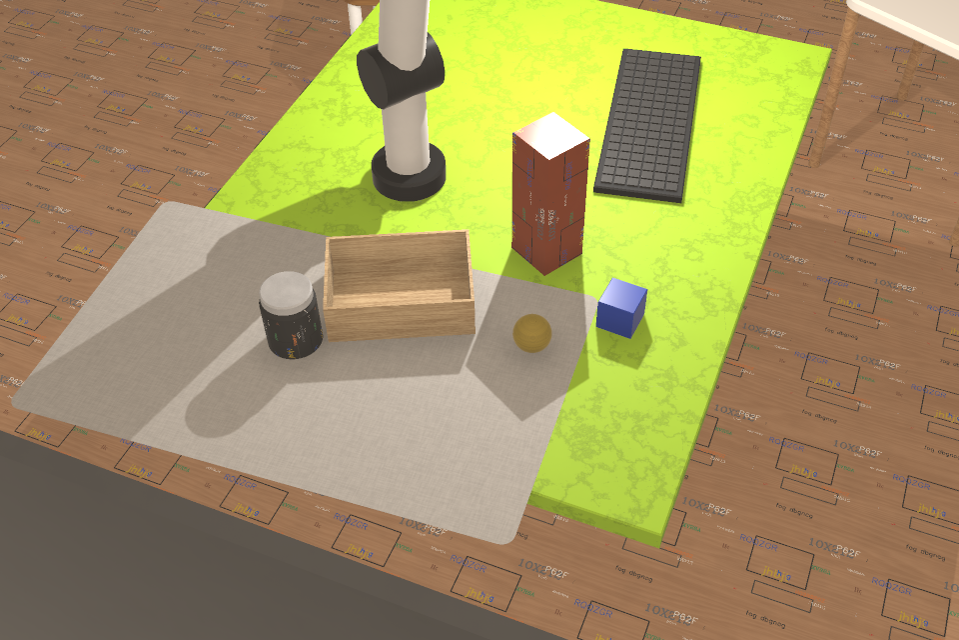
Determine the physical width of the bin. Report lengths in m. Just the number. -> 0.2
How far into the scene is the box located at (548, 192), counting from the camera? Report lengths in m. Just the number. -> 1.45
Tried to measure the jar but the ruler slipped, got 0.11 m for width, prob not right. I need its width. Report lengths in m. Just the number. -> 0.07
